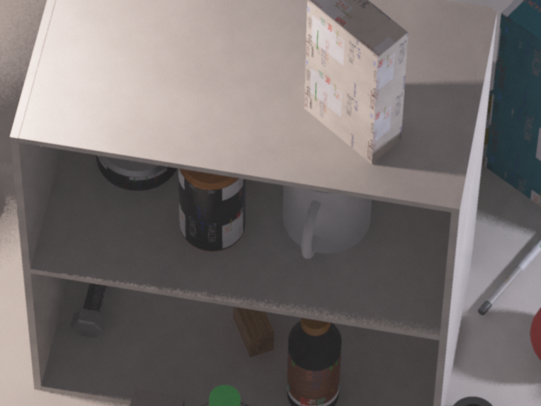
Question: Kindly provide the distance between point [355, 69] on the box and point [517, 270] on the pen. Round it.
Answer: 0.6 m

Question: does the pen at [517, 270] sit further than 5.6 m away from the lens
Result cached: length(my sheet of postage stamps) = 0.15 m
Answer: no

